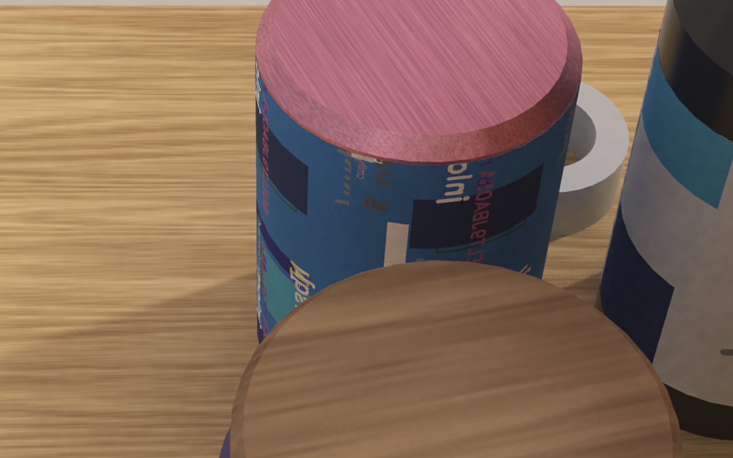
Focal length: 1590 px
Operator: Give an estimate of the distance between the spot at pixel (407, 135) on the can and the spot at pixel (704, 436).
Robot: 0.139 m
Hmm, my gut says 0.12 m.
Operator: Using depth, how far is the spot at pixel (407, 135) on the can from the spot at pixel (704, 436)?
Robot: 0.139 m
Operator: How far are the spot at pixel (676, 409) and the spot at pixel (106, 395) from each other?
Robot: 0.15 m
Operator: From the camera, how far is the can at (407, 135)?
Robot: 0.334 m
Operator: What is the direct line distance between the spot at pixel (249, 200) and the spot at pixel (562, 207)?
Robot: 0.092 m
